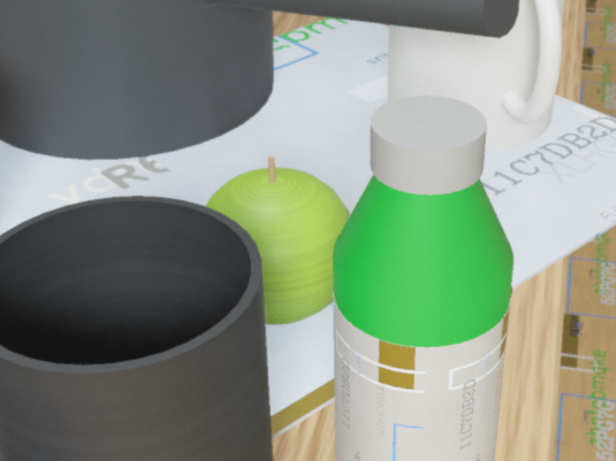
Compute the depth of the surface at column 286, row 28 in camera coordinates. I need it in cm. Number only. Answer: 67.4
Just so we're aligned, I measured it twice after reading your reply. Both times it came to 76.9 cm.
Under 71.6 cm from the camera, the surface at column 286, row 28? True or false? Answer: false
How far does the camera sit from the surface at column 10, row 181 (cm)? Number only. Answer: 59.4
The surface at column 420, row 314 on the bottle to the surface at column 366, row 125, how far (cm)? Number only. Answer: 33
